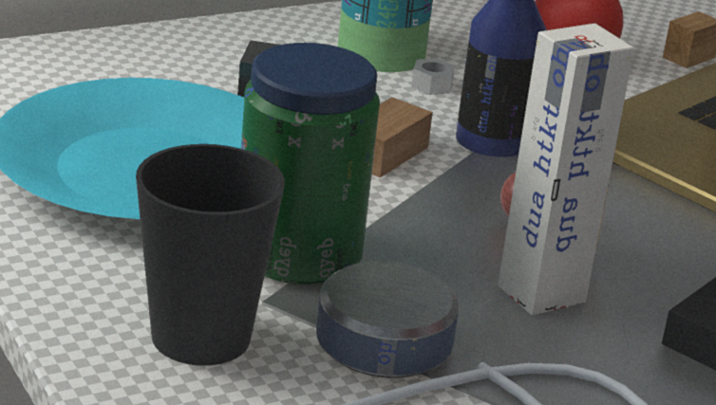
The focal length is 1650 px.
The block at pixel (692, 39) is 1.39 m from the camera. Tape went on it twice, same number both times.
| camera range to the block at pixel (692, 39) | 1.39 m. |
